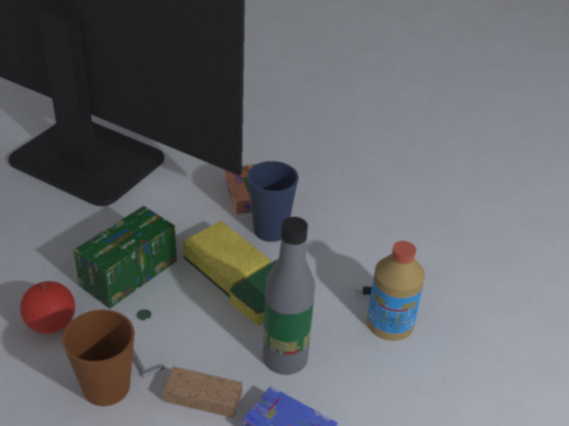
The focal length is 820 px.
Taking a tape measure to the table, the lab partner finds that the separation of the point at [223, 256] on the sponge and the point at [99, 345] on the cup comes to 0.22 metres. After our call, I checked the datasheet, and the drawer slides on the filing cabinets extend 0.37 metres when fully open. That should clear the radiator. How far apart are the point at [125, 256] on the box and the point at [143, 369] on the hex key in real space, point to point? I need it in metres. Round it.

0.15

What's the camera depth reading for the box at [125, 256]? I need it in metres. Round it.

1.06

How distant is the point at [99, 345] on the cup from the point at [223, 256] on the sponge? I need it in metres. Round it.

0.22

